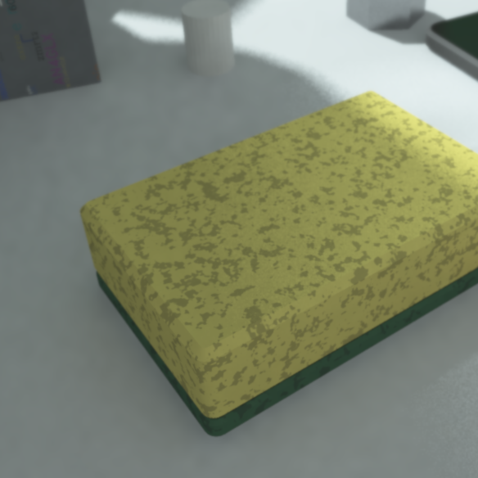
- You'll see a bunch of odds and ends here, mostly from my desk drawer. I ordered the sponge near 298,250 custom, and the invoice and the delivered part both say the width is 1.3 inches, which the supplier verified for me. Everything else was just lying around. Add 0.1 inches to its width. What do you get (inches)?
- It works out to 1.4 inches.
